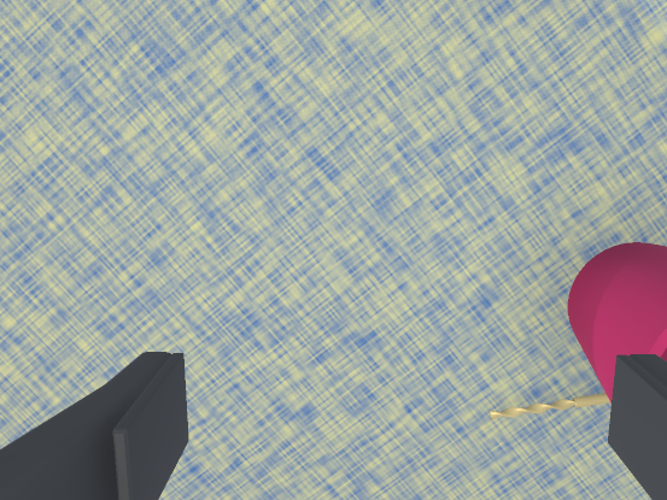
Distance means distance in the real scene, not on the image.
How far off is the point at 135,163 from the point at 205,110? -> About 32 mm
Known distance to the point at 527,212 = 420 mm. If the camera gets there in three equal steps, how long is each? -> 140 mm
